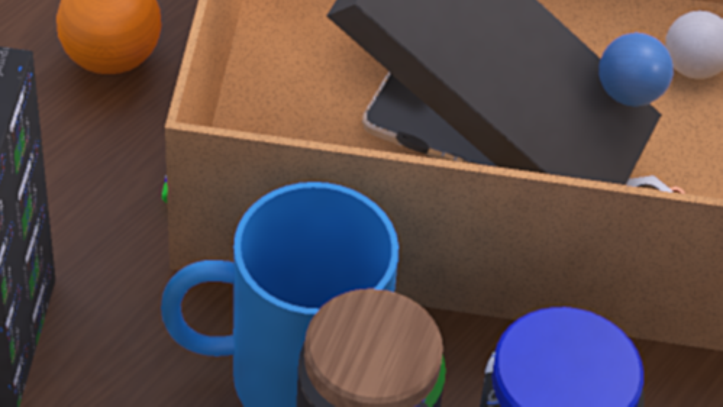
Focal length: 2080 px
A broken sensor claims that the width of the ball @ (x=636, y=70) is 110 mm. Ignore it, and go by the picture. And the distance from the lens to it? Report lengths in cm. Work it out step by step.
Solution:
Physical size ≈ 3.9 cm
Endpoints: (599, 69), (673, 69)
Size in the image = 673 - 599 = 74 px
Distance from the camera = focal length * physical size / size in the image = 2080 * 3.9 / 74 = 109.6 cm
